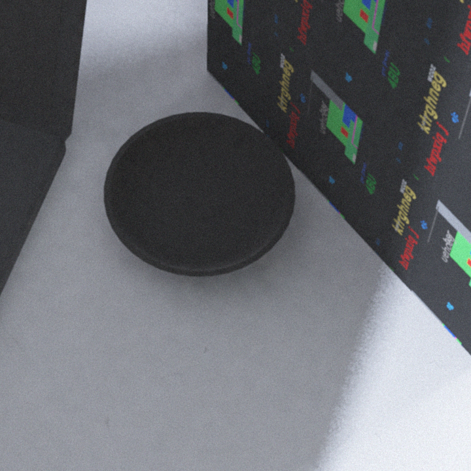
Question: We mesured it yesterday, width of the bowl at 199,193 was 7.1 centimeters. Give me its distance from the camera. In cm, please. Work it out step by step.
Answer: Real span = 7.1 cm (your figure)
Opposite edges: (103, 194), (295, 194)
Span in the image = 295 − 103 = 192 px
Focal length ≈ 1410 px
Depth = focal length × real span ÷ span in the image = 1410 × 7.1 ÷ 192 = 52.1 cm
